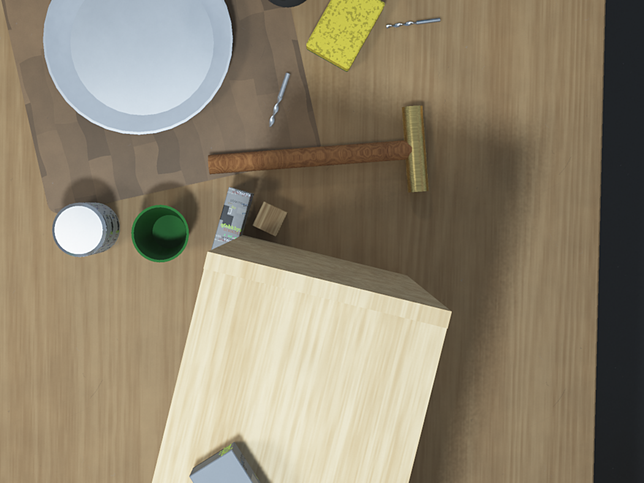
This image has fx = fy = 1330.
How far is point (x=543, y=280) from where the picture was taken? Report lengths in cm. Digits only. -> 174.6
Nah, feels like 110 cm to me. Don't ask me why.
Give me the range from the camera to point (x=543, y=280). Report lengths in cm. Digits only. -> 174.6
